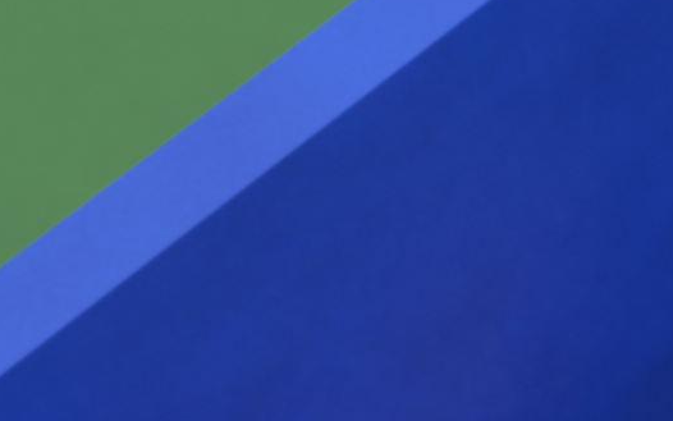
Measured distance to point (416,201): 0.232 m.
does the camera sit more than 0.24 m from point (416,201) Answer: no
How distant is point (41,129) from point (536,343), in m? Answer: Straight line: 0.205 m.
